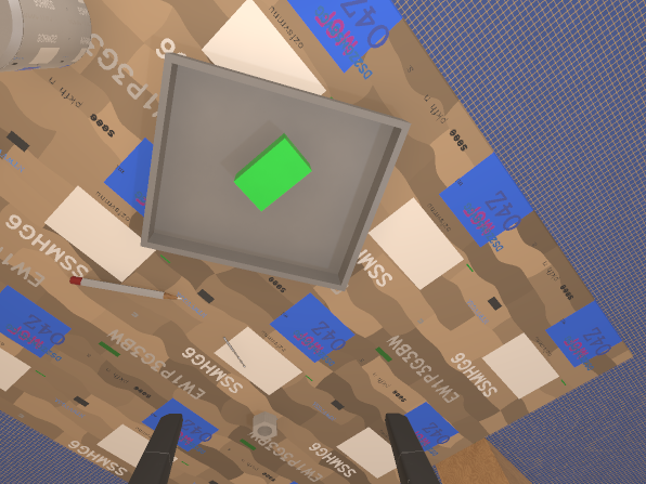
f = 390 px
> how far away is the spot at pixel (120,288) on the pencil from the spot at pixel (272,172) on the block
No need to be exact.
0.22 m
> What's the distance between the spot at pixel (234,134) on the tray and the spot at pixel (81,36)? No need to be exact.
0.15 m
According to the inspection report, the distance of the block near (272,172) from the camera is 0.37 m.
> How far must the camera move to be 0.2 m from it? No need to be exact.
0.17 m
